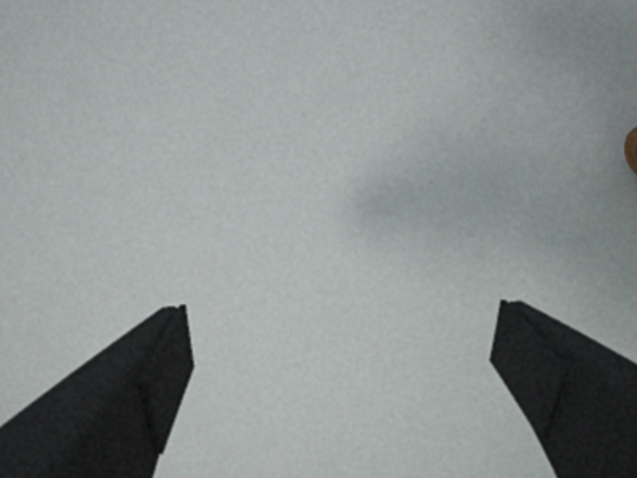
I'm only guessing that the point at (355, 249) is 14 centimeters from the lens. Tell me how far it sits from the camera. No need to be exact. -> The depth of the point at (355, 249) is 19 centimeters.
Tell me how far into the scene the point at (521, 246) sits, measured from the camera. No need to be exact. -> In camera coordinates, the point at (521, 246) has a depth of 17 centimeters.
